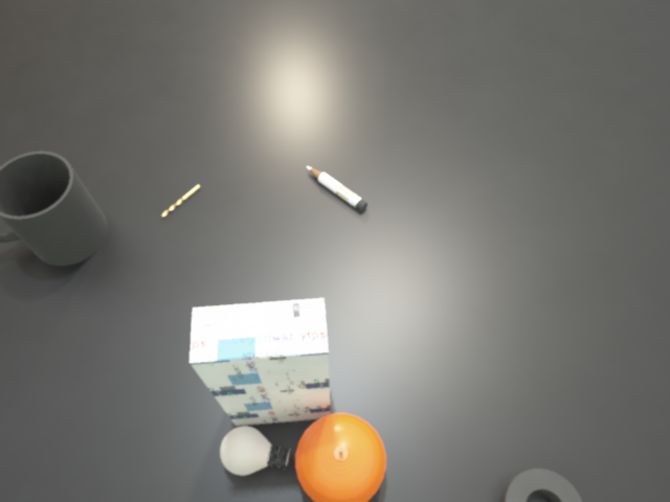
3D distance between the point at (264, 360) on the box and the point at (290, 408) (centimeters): 12.5
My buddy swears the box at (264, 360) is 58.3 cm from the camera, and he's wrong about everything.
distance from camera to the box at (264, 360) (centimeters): 34.3
